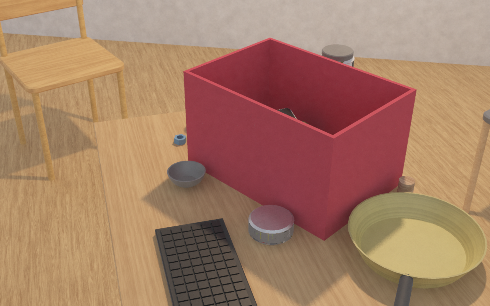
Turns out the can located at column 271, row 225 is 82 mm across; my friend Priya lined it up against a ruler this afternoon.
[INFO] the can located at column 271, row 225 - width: 82 mm
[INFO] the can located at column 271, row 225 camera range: 1119 mm
